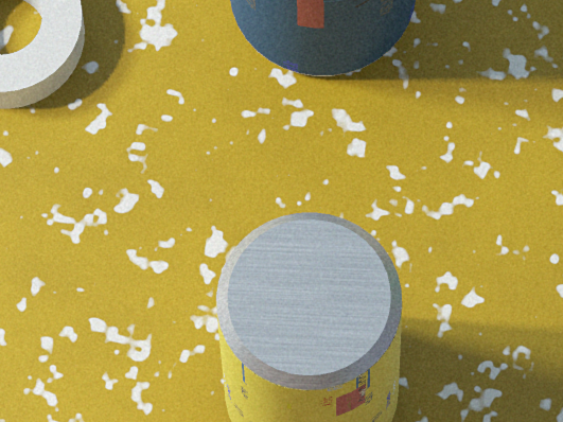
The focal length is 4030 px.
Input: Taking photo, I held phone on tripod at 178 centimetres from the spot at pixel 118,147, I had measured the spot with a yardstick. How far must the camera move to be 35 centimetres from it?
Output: 143 centimetres
